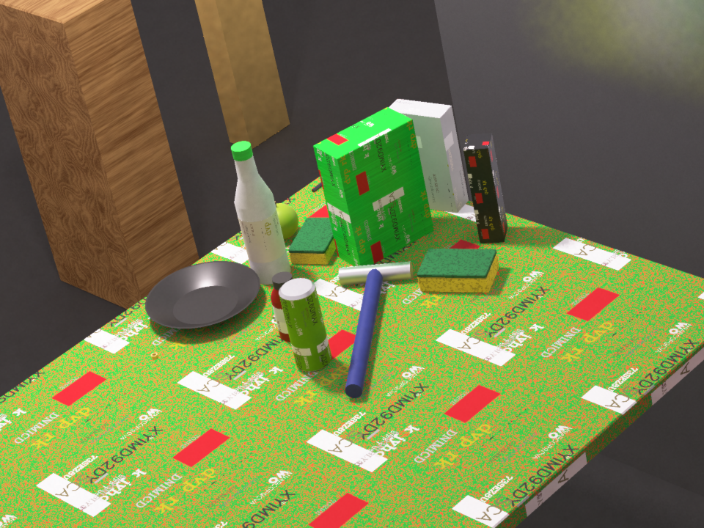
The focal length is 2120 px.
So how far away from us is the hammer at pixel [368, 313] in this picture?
~3.11 m
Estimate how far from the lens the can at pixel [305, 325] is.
~3.01 m
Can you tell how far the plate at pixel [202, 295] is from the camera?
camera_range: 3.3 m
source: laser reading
3.3 m
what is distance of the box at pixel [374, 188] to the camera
~3.24 m
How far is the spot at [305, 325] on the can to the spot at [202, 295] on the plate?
~0.32 m
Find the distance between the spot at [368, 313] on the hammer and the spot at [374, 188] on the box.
~0.21 m
